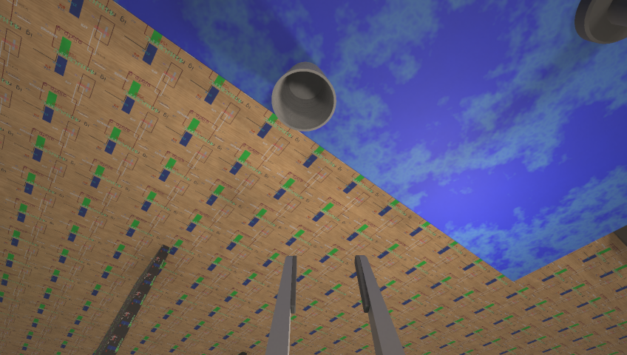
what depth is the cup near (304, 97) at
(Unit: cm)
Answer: Approx. 43.9cm.
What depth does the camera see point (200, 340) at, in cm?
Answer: Approx. 240.6cm.
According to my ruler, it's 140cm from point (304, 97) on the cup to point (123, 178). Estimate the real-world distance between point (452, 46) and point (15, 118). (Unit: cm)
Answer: Approx. 175.7cm.
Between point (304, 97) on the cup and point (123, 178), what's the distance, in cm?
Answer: 140cm.
